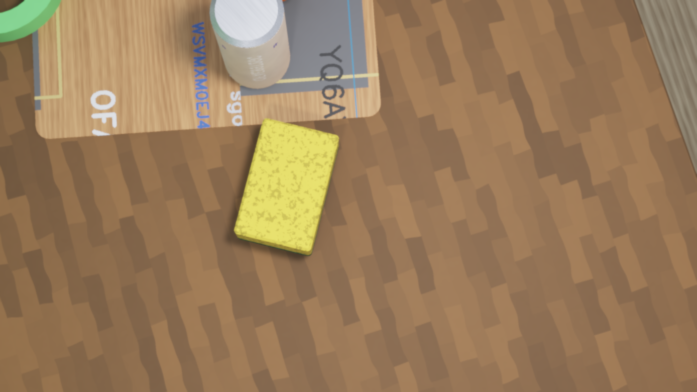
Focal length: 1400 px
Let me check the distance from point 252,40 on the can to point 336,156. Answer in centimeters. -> about 15.7cm
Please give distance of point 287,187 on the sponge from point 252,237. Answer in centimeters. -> about 4.7cm
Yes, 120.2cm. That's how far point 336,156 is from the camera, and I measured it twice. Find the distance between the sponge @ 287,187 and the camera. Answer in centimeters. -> about 116.1cm
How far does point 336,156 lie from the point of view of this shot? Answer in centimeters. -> 120.2cm
